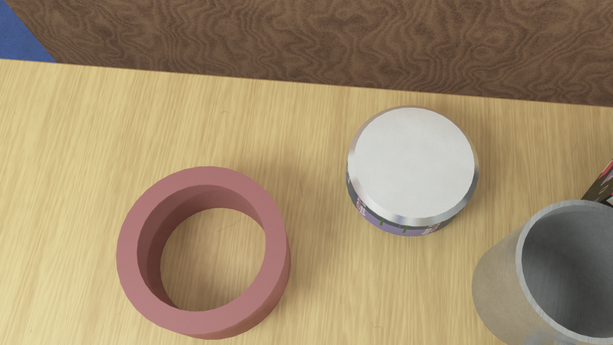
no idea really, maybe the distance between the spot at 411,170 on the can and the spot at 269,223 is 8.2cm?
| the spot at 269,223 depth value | 31.3cm |
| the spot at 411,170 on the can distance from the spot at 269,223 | 9.7cm |
